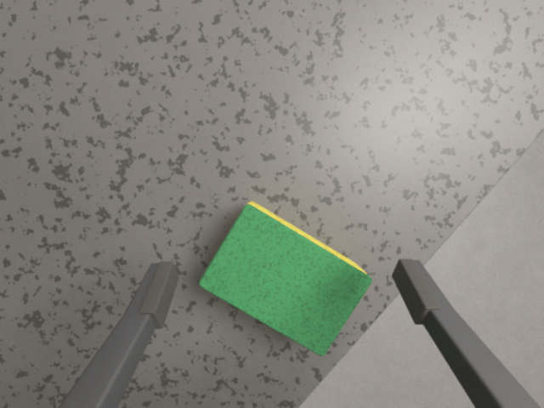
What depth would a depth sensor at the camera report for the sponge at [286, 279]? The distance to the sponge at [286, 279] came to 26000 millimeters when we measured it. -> Roughly 158 millimeters. The 26000 millimeters figure must have the wrong number or unit.
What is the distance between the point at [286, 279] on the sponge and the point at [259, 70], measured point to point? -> 140 millimeters
